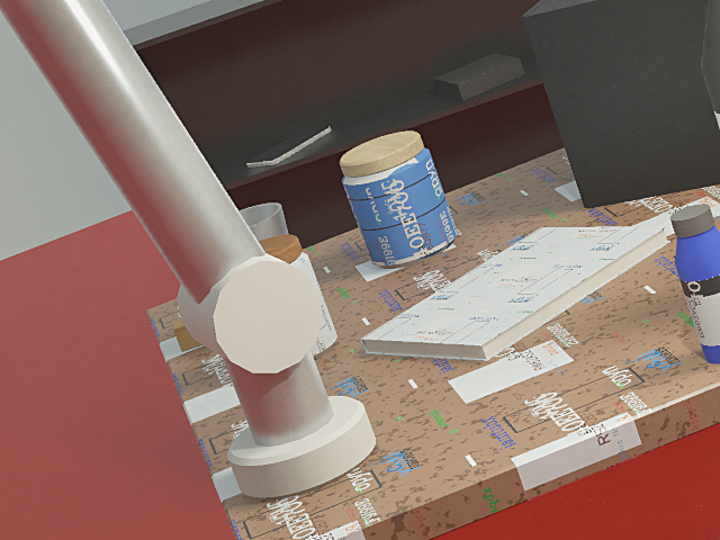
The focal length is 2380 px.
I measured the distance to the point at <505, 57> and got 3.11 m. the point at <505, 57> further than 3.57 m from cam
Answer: No.
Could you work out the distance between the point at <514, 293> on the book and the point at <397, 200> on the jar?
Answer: 0.2 m
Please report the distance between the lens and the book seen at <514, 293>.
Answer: 1.6 m from the camera.
